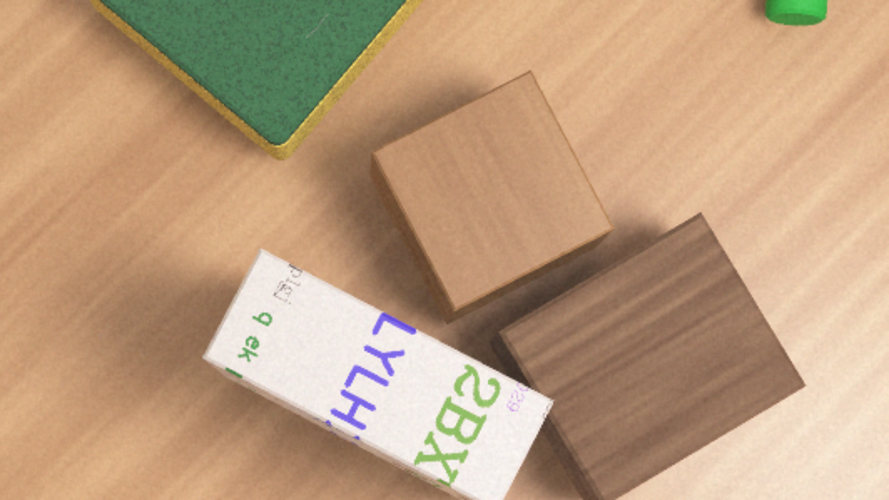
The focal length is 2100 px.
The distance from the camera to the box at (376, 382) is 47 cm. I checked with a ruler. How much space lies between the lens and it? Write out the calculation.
Depth = 47.0 cm, as given
So the depth is 47.0 cm.
